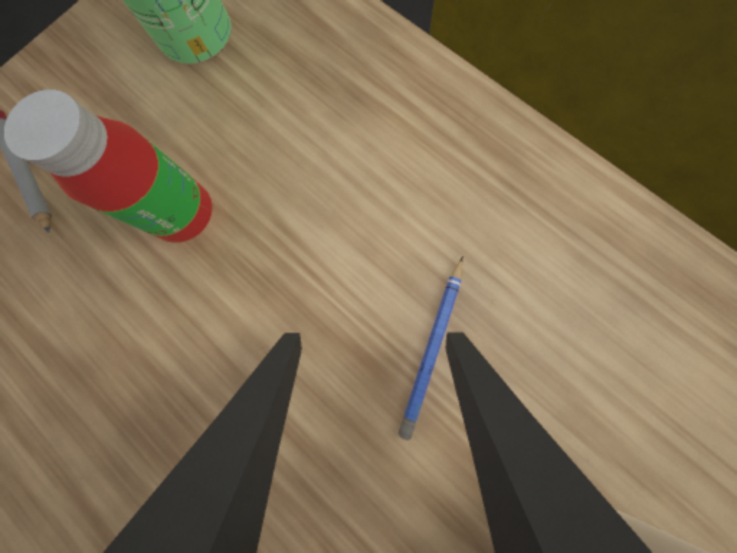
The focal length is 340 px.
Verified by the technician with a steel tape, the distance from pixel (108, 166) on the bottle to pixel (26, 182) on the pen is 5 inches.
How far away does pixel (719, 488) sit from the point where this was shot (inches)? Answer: 7
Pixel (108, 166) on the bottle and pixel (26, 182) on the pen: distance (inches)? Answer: 5
